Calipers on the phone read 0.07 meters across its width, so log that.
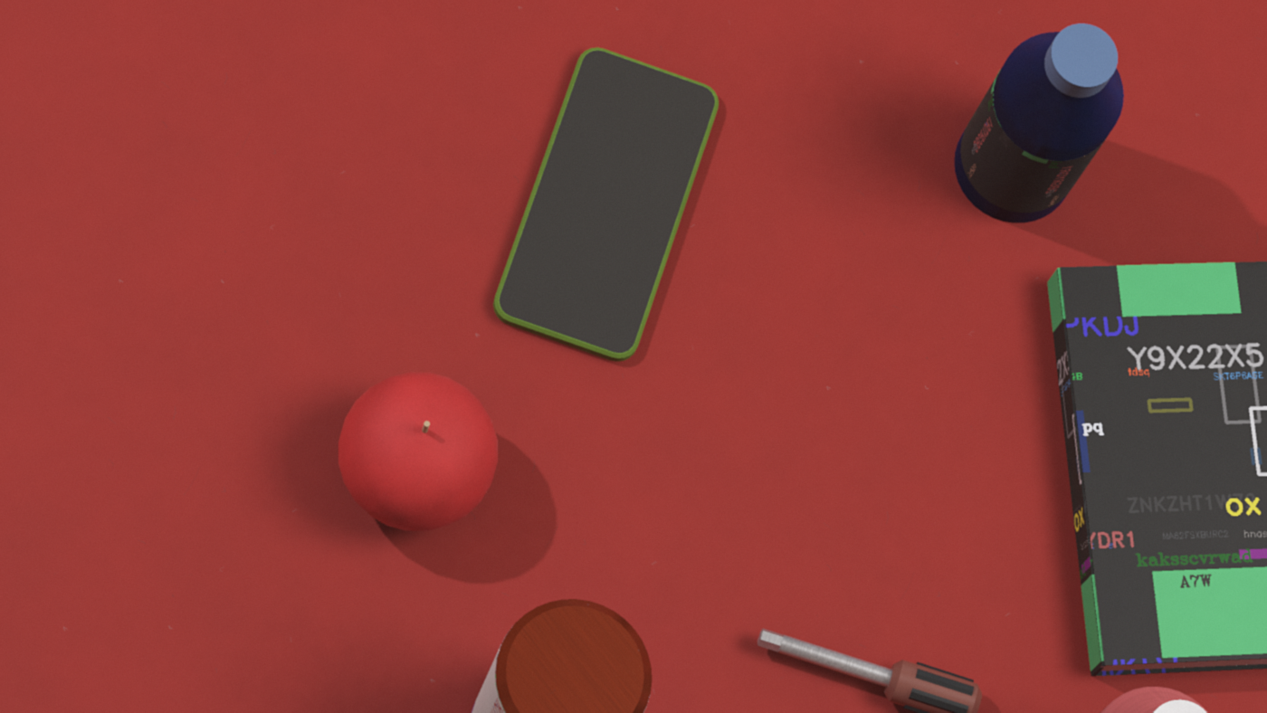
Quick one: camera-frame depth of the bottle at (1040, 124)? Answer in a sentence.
Measured from the camera, the bottle at (1040, 124) is 1.9 meters away.

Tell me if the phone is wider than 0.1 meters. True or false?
False.

